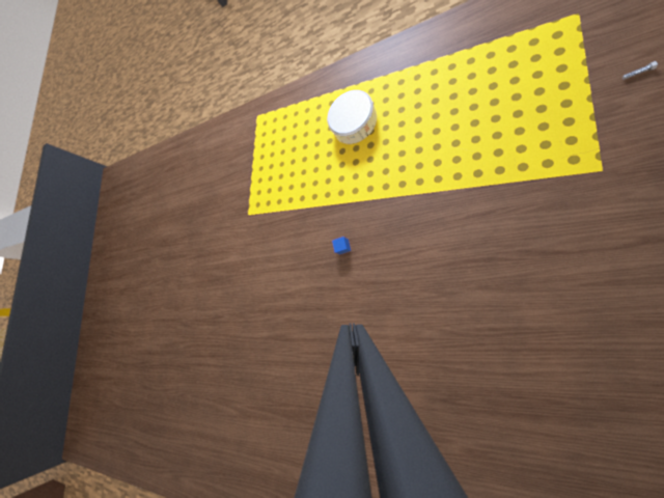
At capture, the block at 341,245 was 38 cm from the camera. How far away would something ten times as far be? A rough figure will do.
That comes to 380 cm.
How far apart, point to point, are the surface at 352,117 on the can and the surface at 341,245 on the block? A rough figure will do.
It comes to 19 cm.
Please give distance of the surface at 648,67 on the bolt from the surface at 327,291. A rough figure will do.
44 cm
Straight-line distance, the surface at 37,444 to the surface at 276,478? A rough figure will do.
Straight line: 60 cm.
